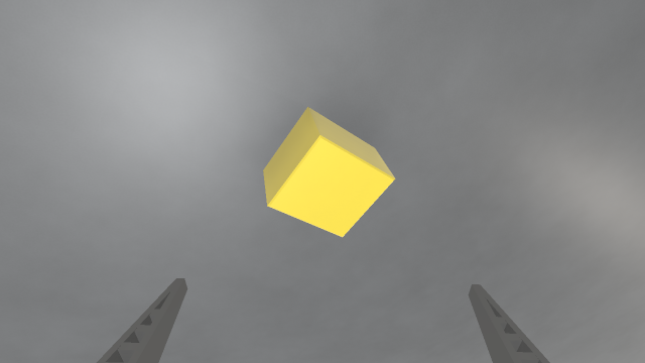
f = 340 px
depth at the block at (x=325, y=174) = 18.7cm
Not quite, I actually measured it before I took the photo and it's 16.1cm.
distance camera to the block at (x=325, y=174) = 16.1cm
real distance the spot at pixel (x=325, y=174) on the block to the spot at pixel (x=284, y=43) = 6.3cm
